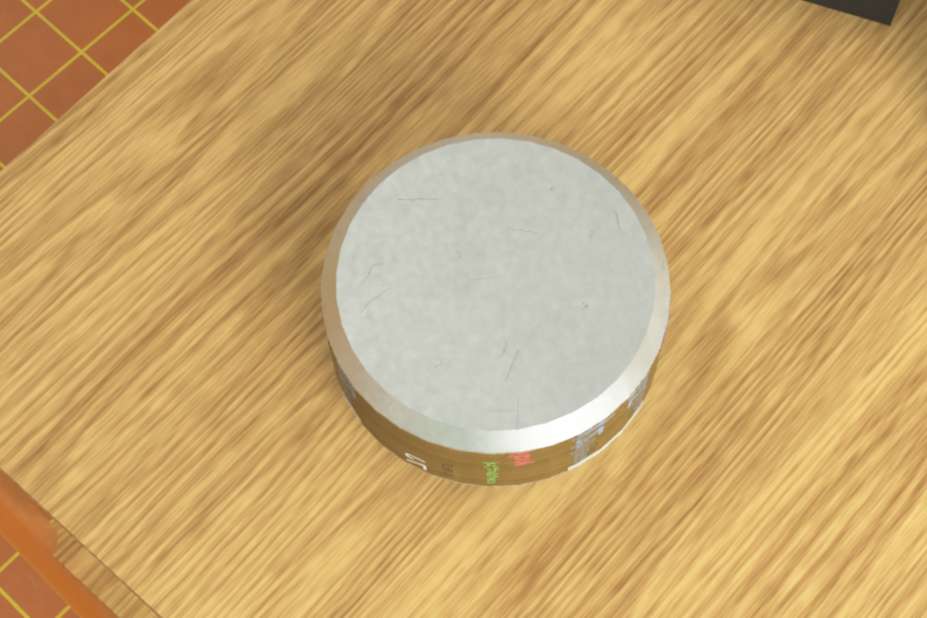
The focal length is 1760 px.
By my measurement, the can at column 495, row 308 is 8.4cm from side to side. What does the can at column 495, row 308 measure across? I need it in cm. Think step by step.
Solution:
Actual span = 8.4 cm, as given
No estimate is needed, so the answer is 8.4 cm.
